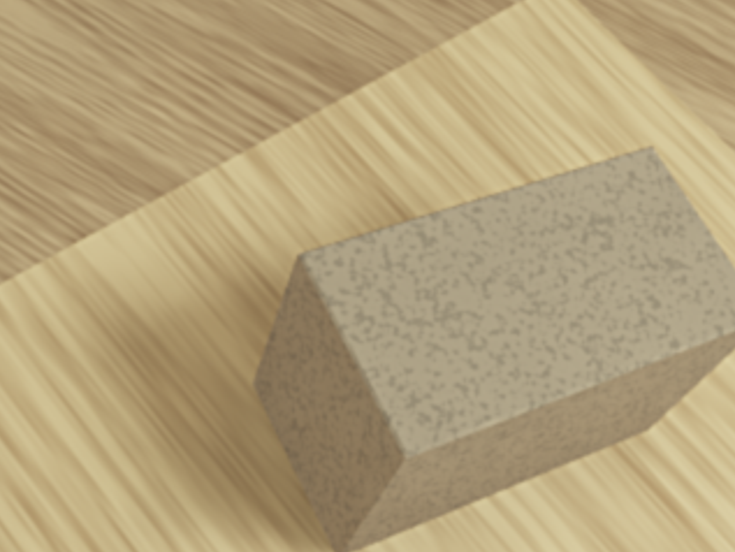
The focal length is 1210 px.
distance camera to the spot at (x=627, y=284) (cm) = 31.3
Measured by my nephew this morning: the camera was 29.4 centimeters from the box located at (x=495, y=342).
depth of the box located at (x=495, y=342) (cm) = 29.4
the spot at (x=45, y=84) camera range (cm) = 39.4
